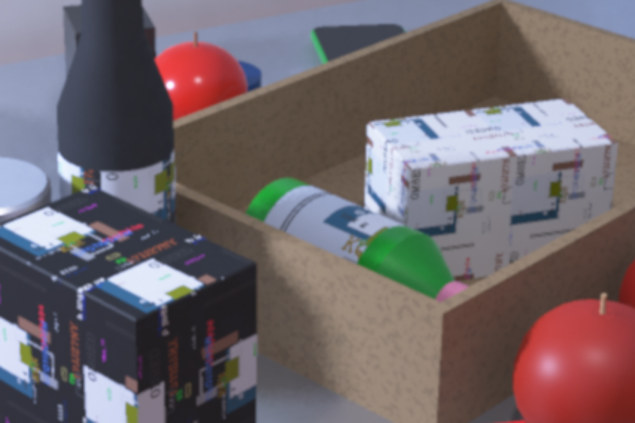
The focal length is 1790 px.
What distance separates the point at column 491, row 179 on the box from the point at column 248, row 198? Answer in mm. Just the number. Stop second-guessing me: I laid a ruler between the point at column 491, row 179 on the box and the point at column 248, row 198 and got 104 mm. 104
